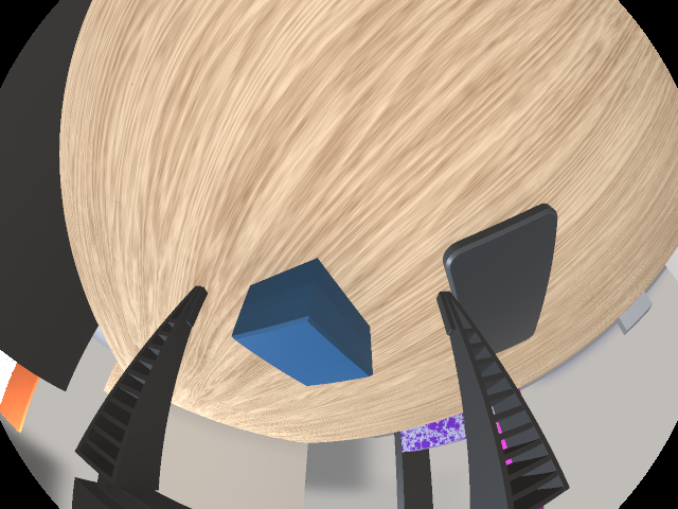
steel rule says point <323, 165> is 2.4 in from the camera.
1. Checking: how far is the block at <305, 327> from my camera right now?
The camera sees the block at <305, 327> at a depth of 2.5 in.
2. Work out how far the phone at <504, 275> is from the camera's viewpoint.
The phone at <504, 275> has a depth from the camera of 3 in.
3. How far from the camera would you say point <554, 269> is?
Measured from the camera, point <554, 269> is 3.3 in away.
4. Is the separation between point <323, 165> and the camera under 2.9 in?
yes
